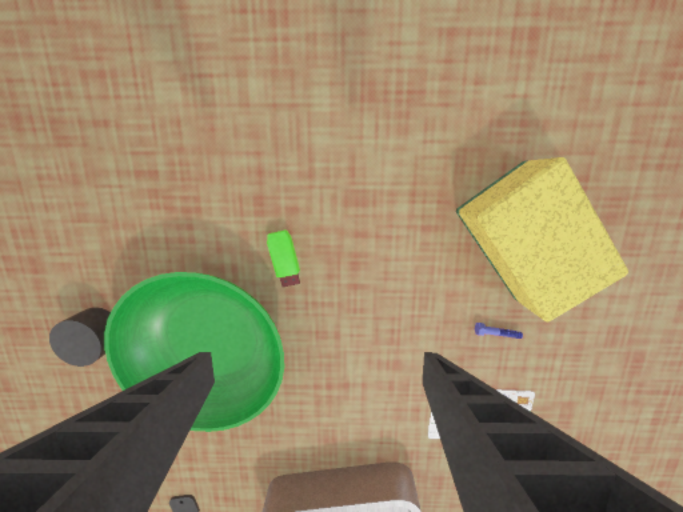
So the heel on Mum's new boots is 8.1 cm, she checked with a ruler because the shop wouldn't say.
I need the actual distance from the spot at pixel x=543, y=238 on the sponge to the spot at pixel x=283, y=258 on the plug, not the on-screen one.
17.1 cm
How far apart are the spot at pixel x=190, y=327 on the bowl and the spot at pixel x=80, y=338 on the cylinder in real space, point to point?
7.6 cm
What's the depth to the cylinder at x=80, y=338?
22.5 cm
